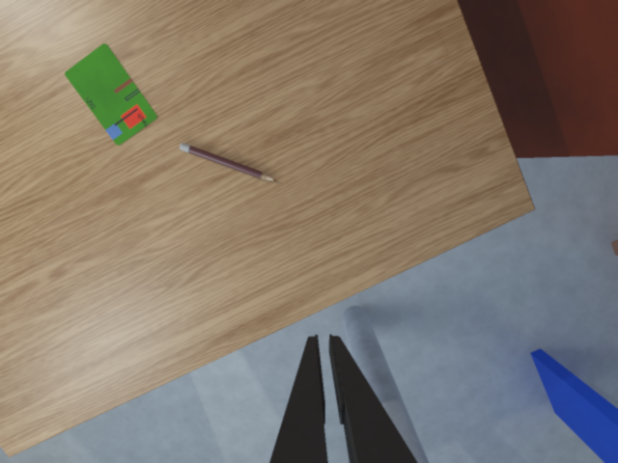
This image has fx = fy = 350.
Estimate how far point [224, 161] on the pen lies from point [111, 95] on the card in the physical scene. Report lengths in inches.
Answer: 5.2 inches
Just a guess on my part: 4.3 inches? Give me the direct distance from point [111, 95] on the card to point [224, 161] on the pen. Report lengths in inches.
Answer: 5.2 inches
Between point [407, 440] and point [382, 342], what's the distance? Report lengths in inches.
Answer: 25.1 inches
